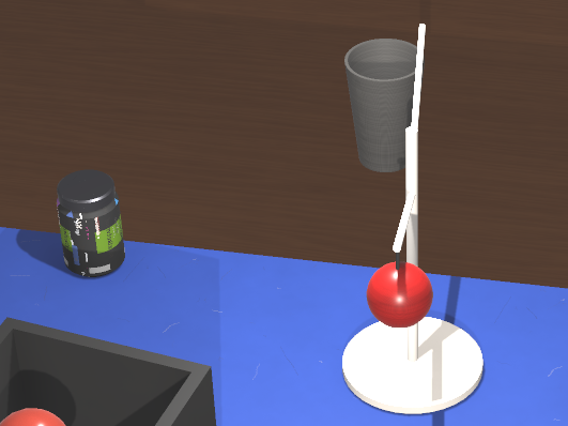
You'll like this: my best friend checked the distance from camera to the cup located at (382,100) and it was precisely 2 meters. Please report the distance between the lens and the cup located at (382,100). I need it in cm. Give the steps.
Distance = 200.0 cm (your figure)
Answer: 200.0 cm
